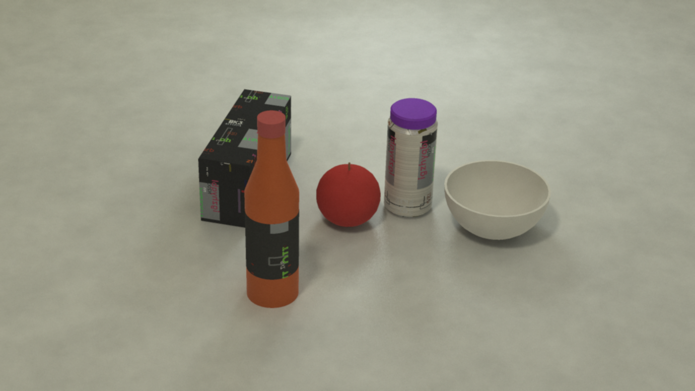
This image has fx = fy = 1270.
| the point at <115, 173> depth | 1.68 m. |
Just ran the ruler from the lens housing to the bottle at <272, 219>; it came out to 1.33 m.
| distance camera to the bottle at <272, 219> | 1.33 m. |
